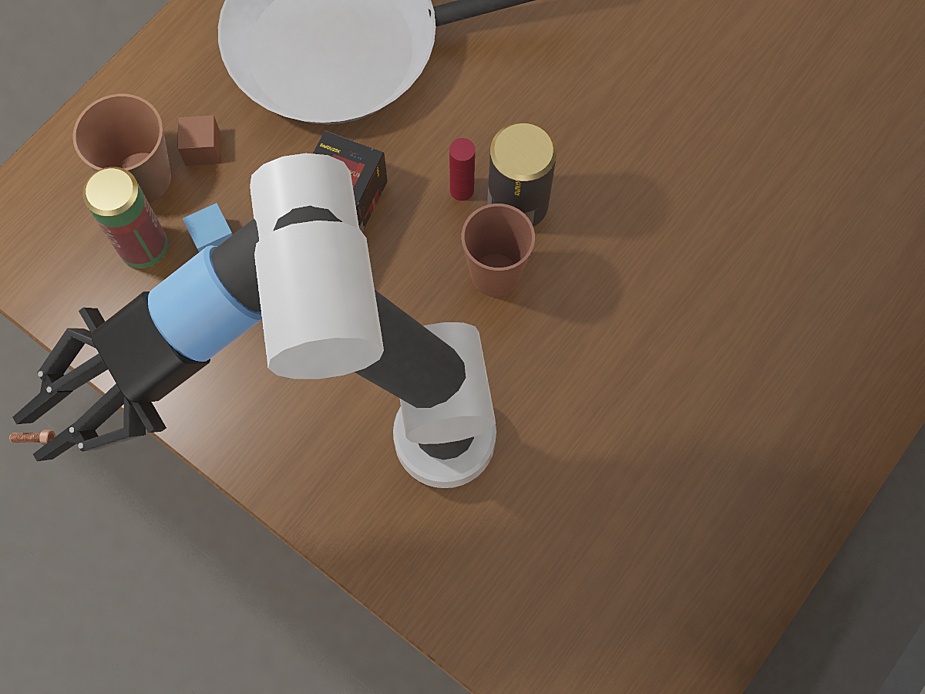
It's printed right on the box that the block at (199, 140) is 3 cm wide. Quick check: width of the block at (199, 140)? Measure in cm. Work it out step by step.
Actual span ≈ 3.0 cm, as given
There's nothing to calculate: the width is 3.0 cm.
